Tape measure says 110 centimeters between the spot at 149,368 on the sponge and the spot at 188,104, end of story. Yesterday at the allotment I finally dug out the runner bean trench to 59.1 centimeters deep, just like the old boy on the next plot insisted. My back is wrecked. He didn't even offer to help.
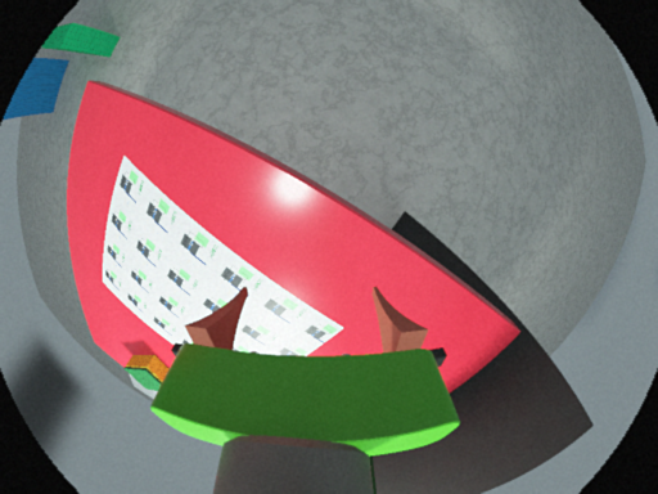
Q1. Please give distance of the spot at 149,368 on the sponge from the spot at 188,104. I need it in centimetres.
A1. 110 centimeters

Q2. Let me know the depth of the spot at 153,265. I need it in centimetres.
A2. about 18.8 centimeters

